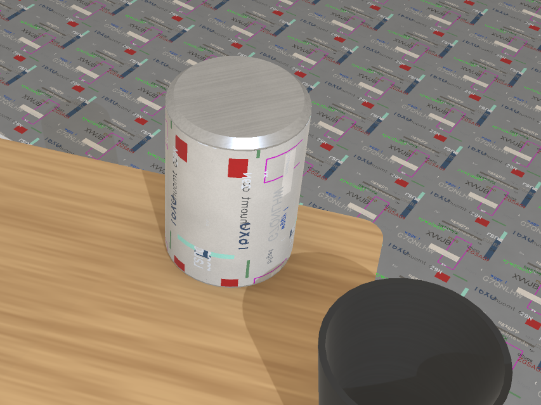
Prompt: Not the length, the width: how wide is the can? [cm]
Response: approx. 7.1 centimetres

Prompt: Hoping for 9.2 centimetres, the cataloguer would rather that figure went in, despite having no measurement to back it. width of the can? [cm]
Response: approx. 7.1 centimetres

